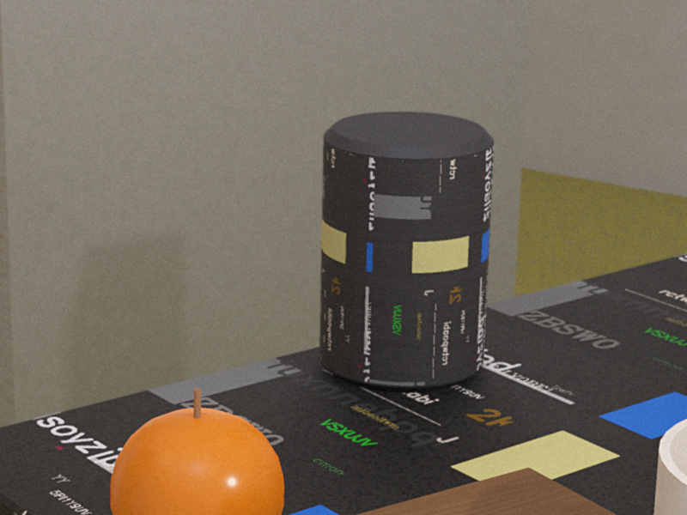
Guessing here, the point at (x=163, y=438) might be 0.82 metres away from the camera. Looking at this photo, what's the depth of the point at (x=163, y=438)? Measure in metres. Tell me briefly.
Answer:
About 0.62 metres.
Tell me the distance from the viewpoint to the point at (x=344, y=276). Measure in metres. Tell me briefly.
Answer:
0.796 metres, roughly.
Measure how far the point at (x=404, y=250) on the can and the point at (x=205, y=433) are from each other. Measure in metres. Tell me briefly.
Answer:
Looks like 0.187 metres.
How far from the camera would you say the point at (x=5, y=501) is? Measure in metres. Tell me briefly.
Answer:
That's 0.694 metres.
